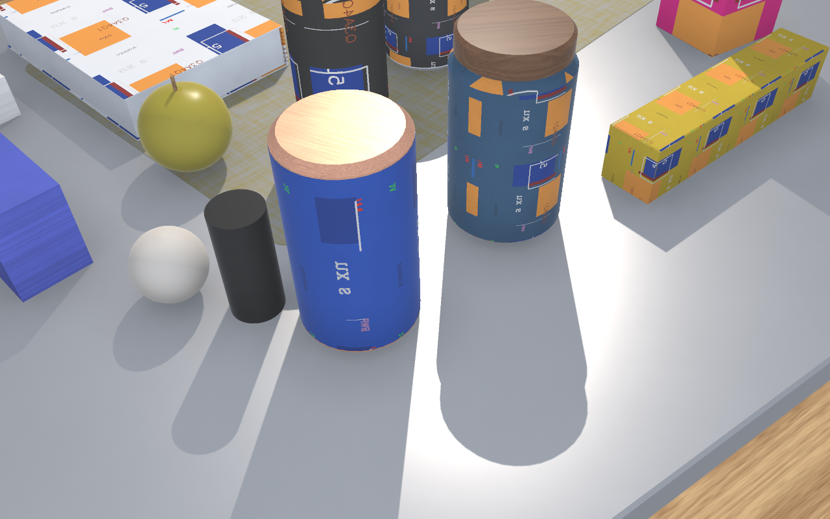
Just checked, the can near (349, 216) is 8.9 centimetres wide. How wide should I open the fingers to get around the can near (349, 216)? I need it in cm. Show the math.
Physical span: about 8.9 cm (as stated)
No estimate is needed, so the answer is 8.9 cm.
